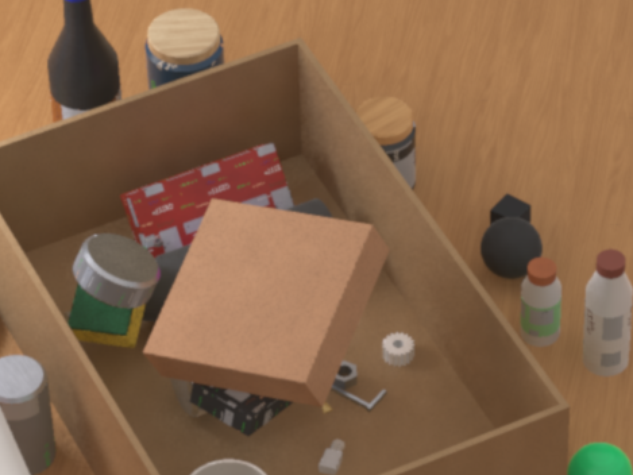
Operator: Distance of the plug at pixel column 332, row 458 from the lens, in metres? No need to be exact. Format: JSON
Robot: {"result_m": 3.6}
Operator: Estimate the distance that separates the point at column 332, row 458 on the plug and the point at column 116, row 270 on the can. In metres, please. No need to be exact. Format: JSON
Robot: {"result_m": 0.3}
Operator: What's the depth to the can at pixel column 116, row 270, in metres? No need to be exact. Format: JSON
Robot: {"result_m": 3.6}
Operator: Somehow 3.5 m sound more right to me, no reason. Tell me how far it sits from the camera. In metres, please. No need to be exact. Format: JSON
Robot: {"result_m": 3.6}
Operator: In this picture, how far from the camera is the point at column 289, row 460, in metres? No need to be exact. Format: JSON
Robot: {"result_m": 3.6}
